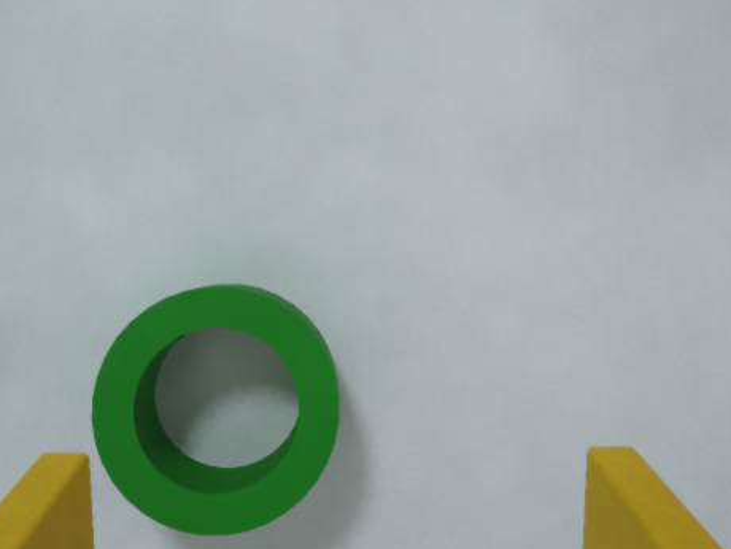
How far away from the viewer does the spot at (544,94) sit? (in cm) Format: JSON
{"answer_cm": 17.3}

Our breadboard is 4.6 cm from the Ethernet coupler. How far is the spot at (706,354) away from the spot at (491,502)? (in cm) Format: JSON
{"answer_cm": 5.8}

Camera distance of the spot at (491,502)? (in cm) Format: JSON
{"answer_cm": 17.4}

